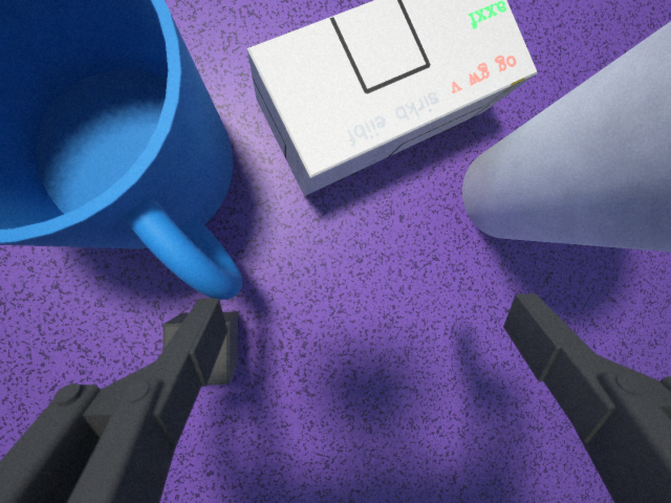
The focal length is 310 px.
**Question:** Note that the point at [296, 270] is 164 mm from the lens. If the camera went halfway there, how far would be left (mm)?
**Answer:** 82 mm.

